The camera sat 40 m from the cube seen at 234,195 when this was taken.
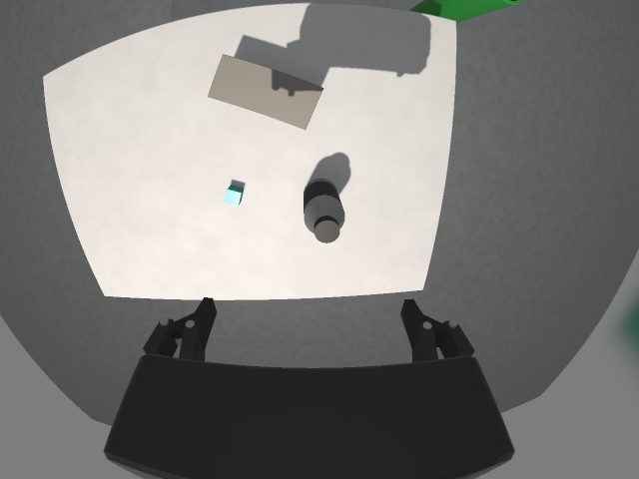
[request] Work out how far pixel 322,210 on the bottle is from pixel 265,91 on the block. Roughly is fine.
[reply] 16 cm.
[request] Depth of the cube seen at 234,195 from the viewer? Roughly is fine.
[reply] I think there's been a mix-up: it looks like 40 cm, not 40 m.
